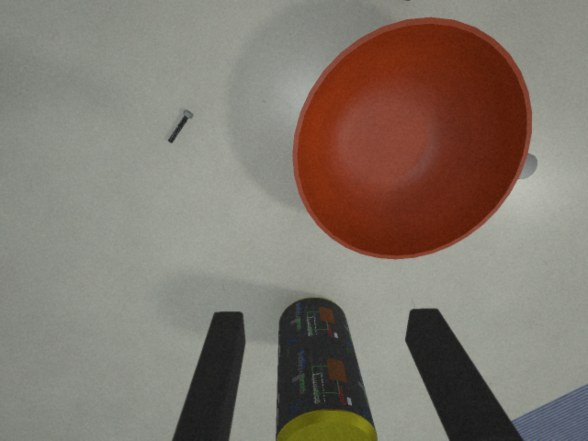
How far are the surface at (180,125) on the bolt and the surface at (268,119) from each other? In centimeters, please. 6.5 cm.
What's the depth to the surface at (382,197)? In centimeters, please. 26 cm.
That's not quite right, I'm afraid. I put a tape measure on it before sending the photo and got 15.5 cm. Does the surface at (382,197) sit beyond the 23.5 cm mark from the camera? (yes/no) No.
